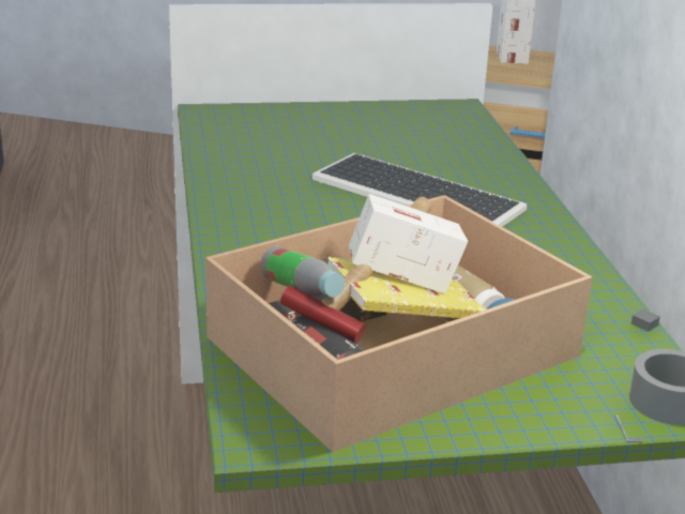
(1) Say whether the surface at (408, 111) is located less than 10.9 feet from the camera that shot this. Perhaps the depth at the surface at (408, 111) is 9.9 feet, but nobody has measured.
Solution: yes
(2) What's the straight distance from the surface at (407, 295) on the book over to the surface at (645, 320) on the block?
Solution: That's roughly 1.2 feet.
